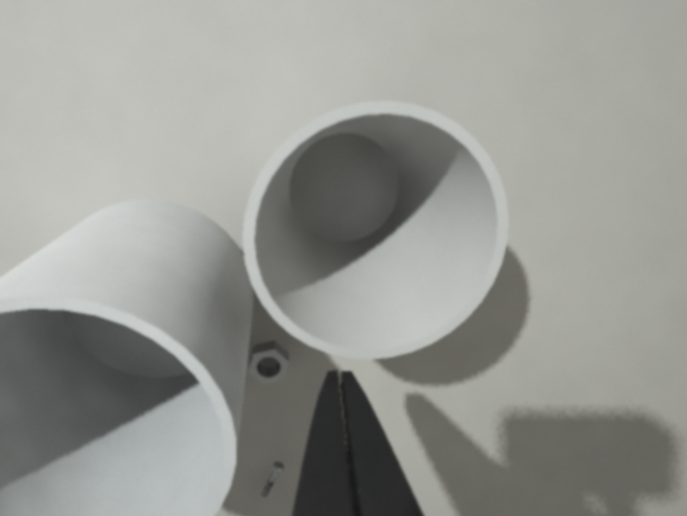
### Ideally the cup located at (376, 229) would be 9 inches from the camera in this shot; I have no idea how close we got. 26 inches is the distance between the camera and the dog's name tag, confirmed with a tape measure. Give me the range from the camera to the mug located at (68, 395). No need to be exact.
7 inches

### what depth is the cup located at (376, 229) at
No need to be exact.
8 inches

